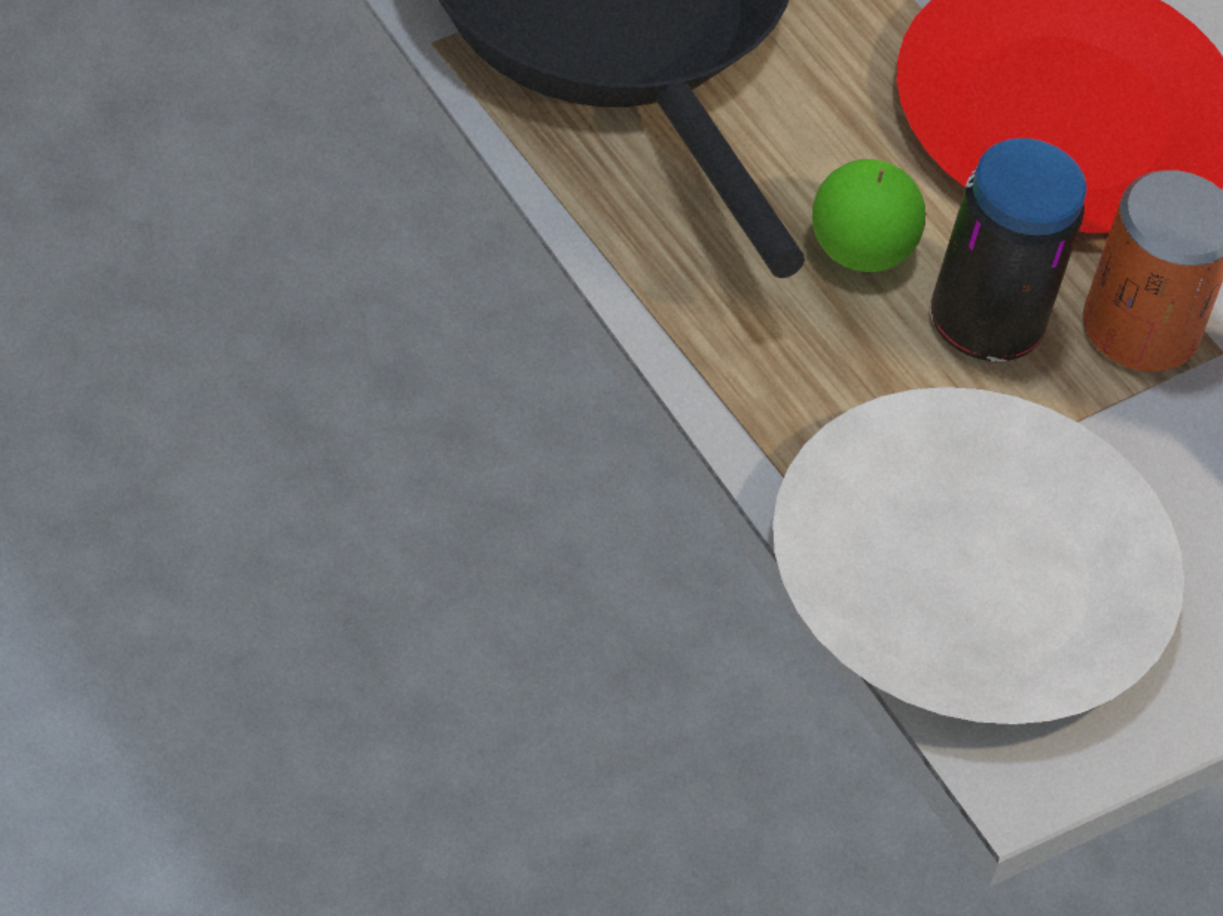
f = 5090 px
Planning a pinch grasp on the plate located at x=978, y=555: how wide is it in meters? 0.24
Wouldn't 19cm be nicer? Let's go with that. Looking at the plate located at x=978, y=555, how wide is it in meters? 0.24
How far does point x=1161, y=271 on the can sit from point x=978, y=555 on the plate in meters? 0.2
